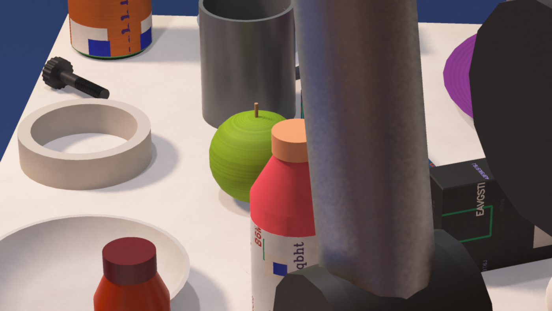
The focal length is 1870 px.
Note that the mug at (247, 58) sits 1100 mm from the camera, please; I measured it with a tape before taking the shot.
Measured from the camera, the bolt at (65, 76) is 1168 mm away.
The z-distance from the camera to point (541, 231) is 985 mm.
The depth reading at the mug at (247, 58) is 1100 mm.
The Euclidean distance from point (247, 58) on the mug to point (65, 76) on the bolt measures 133 mm.
